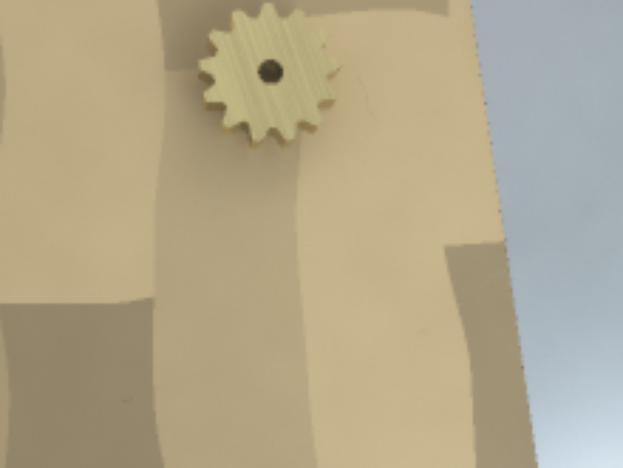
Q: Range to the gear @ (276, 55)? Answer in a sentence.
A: The gear @ (276, 55) sits about 29.3 cm away.
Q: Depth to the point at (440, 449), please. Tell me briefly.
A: Estimated at 29.7 cm.
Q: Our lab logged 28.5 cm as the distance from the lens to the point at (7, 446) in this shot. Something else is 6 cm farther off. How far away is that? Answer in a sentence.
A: That comes to 34.5 cm.
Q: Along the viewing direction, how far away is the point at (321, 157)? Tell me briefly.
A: Depth: 30.1 cm.
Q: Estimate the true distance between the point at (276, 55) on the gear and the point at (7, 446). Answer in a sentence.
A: I get 10.9 cm.
